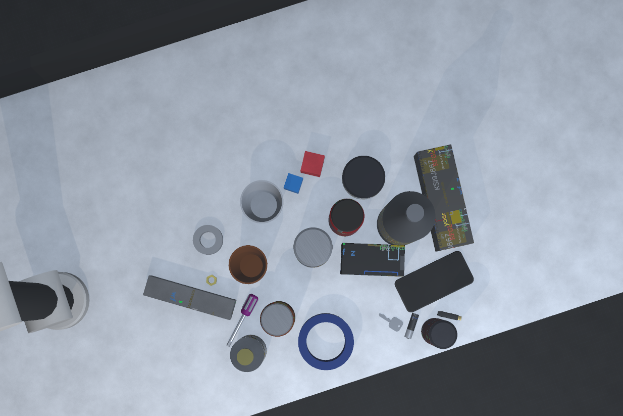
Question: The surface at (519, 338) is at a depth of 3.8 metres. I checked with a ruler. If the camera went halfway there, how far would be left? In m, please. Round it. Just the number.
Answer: 1.9

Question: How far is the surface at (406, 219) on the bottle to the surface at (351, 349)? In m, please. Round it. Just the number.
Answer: 0.5

